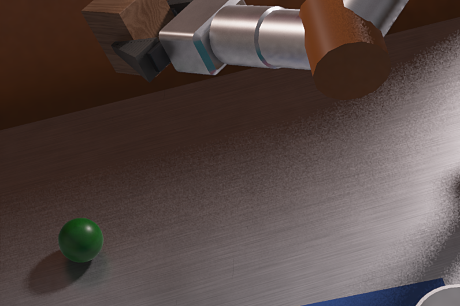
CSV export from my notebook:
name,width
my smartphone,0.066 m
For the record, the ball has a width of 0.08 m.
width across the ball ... 0.08 m.
